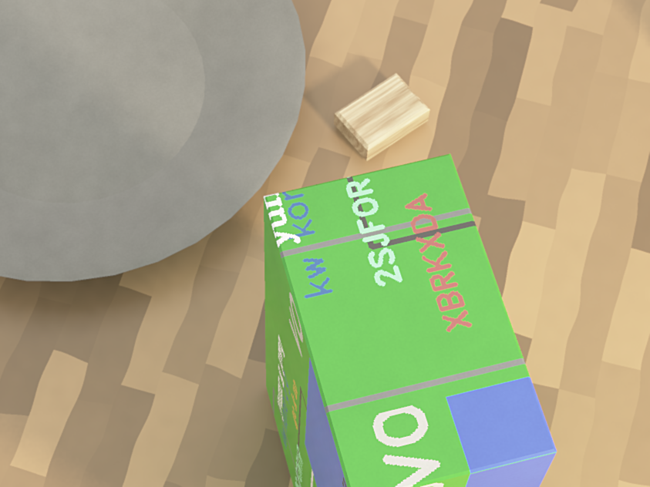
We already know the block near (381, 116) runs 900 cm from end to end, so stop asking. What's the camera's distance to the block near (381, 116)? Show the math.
900 cm can't be right, so I'll go by the picture.
Real span ≈ 3.5 cm
Opposite edges: (347, 139), (415, 94)
Span in pixels = sqrt((415 - 347)^2 + (139 - 94)^2) = 82 px
Focal length ≈ 1570 px
Depth = focal length * real span / span in pixels = 1570 * 3.5 / 82 = 67.0 cm
